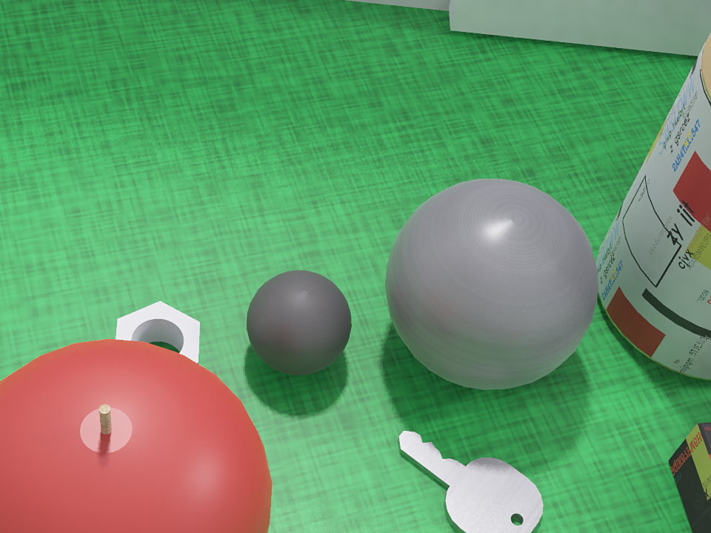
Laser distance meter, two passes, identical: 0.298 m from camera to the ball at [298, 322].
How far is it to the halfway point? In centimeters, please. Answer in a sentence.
That would be 14.9 cm.
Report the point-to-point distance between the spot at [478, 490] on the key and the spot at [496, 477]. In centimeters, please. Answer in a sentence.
It comes to 0.6 cm.
